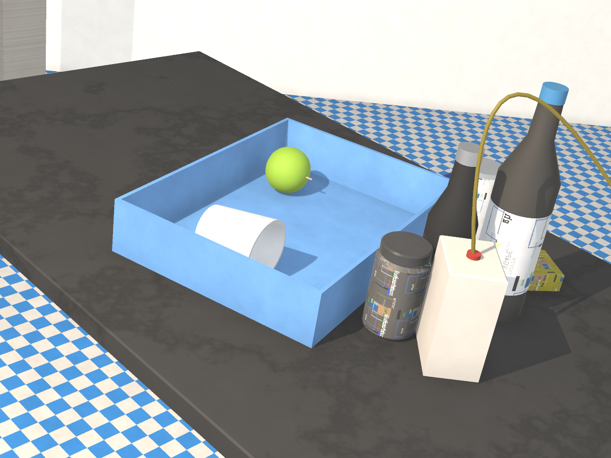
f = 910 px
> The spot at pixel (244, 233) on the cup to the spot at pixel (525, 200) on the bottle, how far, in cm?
33.4
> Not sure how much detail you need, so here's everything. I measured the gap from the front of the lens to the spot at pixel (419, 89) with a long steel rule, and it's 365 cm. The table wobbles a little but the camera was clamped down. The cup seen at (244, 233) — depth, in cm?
99.7
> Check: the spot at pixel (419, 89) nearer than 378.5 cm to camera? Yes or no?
yes
